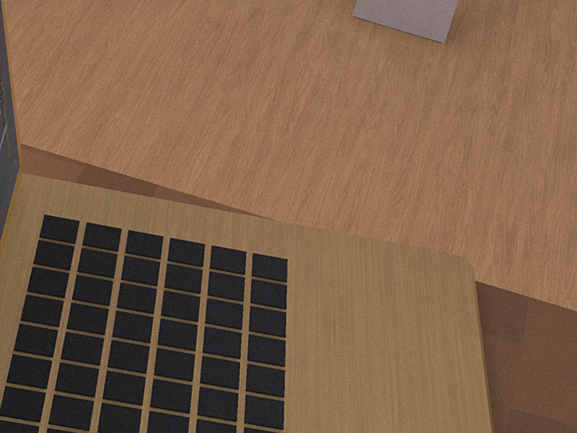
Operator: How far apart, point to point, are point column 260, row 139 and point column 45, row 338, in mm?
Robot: Somewhere around 1453 mm.
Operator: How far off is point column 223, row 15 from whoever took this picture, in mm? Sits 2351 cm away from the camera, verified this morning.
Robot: Roughly 2351 mm. The 2351 cm figure must have the wrong number or unit.
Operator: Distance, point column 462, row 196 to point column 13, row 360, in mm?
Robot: roughly 1496 mm
